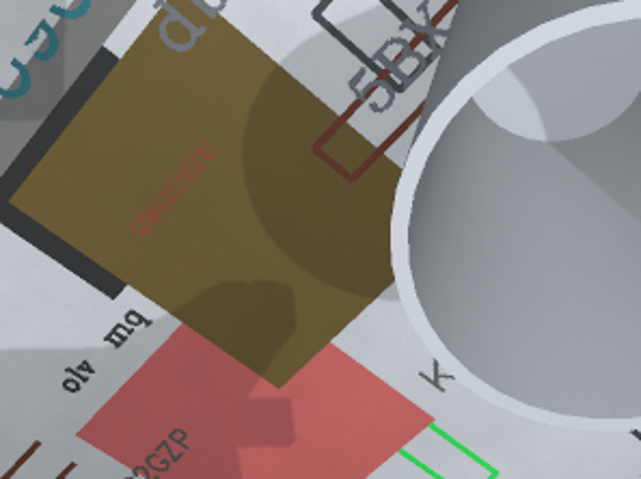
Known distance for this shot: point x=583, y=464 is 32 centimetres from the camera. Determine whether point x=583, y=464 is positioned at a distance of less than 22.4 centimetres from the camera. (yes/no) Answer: No
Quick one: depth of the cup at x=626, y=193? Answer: 23 centimetres
